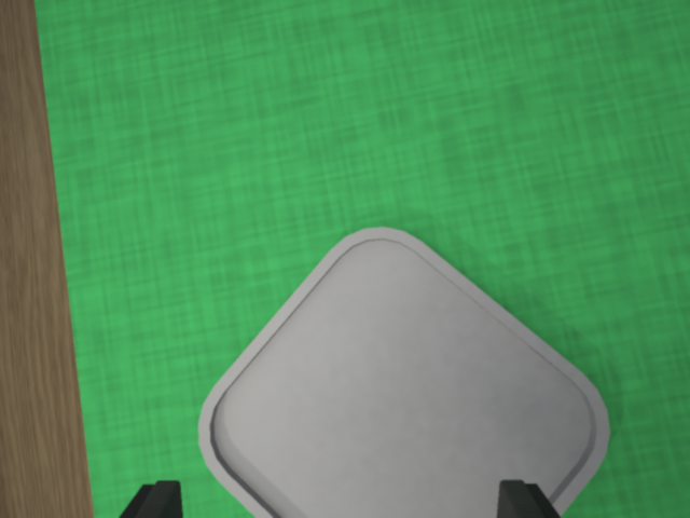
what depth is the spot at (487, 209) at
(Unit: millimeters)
About 318 mm
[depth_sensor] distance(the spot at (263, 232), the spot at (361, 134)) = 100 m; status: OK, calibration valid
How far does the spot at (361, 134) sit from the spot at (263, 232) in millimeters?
About 102 mm, going by the photo. Is 100 m a typo?
